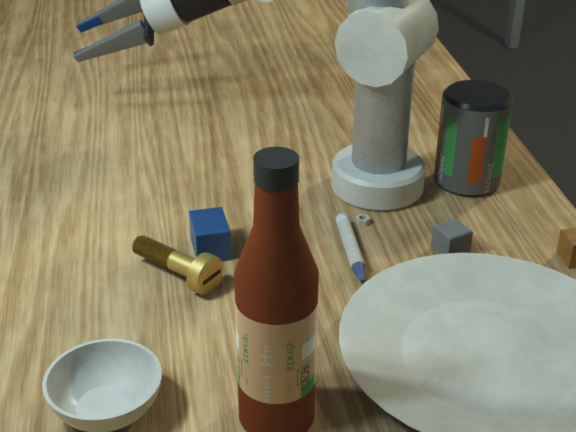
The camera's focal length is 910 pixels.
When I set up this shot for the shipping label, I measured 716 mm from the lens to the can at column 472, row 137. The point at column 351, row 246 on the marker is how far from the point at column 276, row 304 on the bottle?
roughly 211 mm
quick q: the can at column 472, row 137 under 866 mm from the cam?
yep
